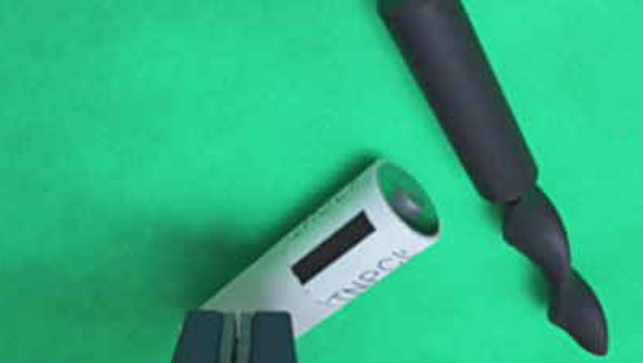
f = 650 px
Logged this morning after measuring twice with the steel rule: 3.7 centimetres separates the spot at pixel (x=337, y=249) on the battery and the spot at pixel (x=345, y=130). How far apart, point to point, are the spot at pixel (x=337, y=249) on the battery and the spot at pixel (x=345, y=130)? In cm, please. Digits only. 3.7
